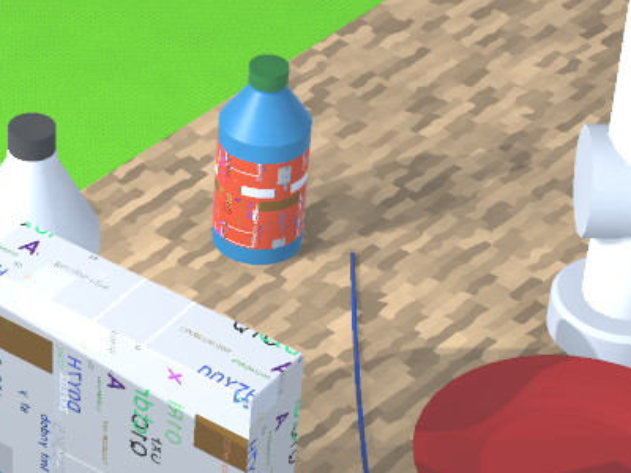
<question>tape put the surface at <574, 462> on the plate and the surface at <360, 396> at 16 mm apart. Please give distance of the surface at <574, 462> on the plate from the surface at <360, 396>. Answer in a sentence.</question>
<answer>Roughly 16cm. The 16 mm figure must have the wrong number or unit.</answer>
